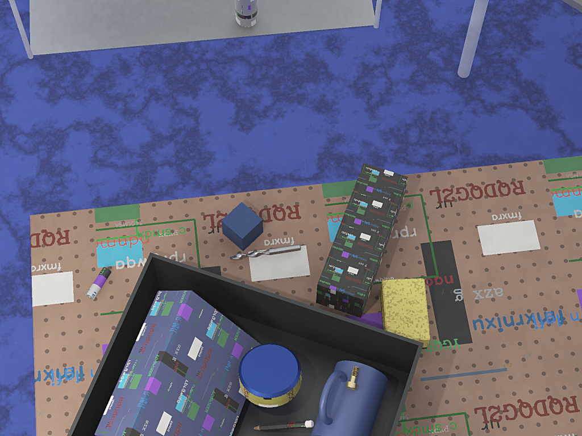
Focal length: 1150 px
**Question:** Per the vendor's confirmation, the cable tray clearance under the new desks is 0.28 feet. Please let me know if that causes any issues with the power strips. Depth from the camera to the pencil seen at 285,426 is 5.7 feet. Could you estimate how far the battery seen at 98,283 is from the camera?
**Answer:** about 6.1 feet

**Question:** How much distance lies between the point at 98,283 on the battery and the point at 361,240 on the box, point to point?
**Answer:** about 1.4 feet

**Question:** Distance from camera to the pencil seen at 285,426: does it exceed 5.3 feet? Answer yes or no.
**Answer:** yes

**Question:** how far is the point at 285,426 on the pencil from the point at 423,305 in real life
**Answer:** about 1 foot

